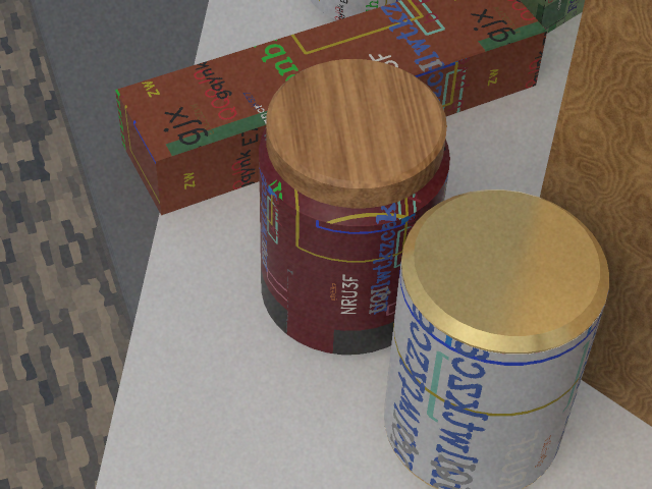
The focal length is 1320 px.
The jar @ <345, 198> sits 49.3 centimetres from the camera.
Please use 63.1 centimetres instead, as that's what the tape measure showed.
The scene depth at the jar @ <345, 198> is 63.1 centimetres.
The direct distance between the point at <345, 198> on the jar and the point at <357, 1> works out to 28.5 centimetres.
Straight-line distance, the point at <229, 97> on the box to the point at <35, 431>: 120.3 centimetres.
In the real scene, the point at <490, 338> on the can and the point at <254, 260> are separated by 23.3 centimetres, point to point.
